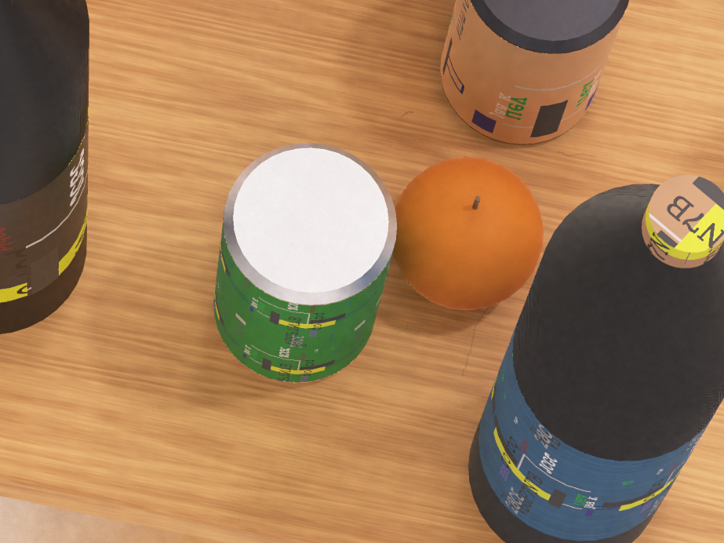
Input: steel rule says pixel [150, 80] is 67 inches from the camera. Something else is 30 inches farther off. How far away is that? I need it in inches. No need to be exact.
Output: 97 inches
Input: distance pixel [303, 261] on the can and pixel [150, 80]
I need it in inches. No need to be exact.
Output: 8 inches
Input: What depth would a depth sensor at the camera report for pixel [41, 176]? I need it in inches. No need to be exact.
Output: 58 inches
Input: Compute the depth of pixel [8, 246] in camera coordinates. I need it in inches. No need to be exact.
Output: 60 inches
